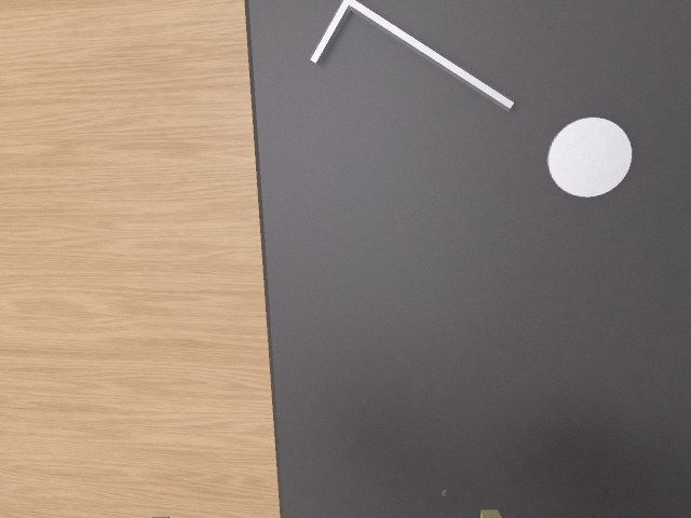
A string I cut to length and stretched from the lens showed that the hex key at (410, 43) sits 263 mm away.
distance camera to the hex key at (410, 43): 263 mm
